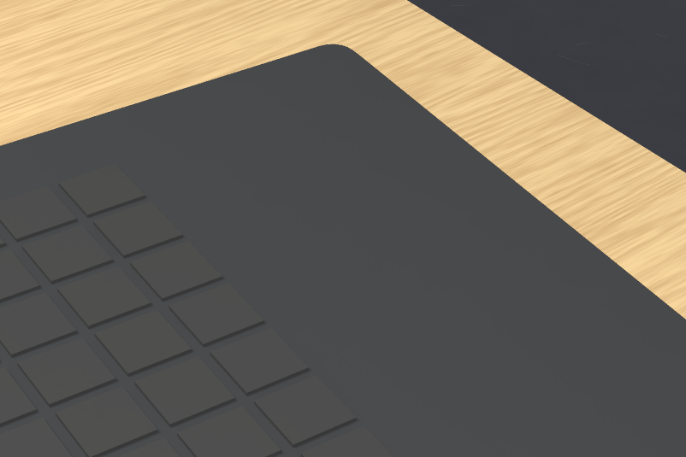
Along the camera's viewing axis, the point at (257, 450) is 38 centimetres out.
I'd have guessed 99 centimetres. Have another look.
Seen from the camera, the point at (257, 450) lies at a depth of 38 centimetres.
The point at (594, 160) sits 50 centimetres from the camera.
